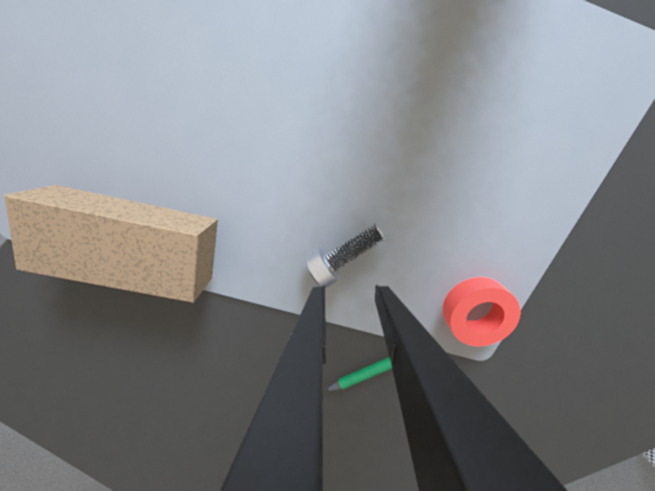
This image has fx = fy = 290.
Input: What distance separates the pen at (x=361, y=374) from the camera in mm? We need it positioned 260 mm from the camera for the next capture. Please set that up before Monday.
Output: 284 mm
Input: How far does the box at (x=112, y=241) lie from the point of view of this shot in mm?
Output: 199 mm
